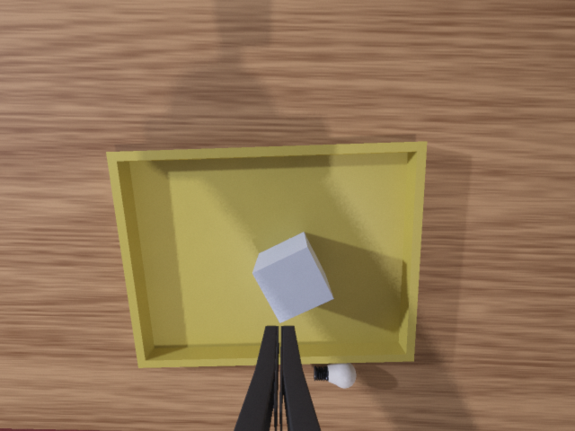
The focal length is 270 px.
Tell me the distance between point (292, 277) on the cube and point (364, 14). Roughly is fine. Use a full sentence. The straight-line distance between point (292, 277) on the cube and point (364, 14) is 22 centimetres.
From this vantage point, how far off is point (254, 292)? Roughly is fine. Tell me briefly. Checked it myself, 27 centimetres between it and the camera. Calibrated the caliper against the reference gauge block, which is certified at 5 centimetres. The camera sees point (254, 292) at a depth of 27 centimetres.
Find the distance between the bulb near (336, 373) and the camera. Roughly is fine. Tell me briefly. The depth at the bulb near (336, 373) is 27 centimetres.
